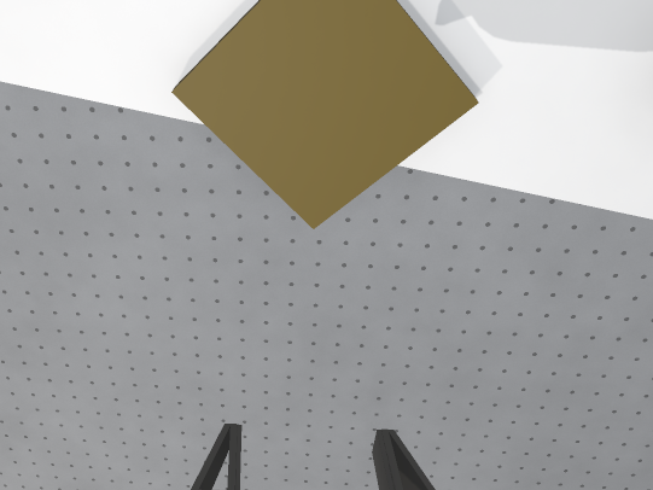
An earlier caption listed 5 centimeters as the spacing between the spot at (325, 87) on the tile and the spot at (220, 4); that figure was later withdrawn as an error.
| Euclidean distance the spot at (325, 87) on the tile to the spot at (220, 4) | 6.4 centimeters |
